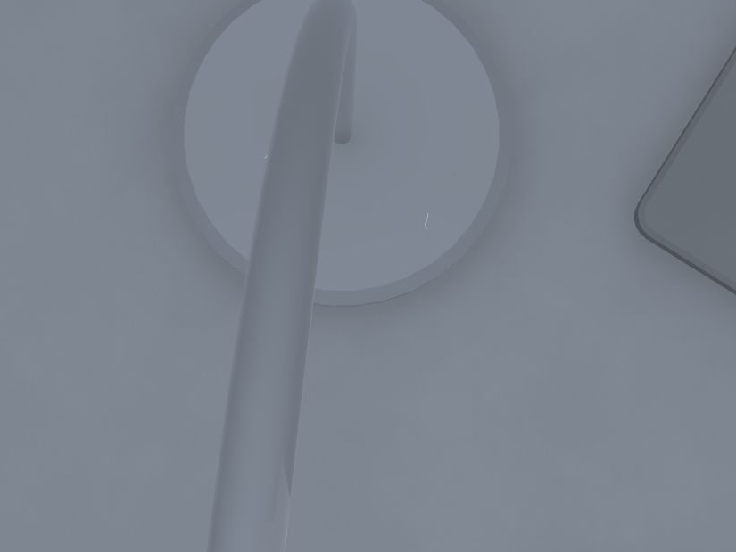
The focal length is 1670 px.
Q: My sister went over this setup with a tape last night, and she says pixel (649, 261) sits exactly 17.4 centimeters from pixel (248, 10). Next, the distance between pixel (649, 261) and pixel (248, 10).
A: 17.4 centimeters
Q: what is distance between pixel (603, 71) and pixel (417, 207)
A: 9 centimeters
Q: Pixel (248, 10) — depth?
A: 60.7 centimeters
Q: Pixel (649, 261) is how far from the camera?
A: 62.1 centimeters
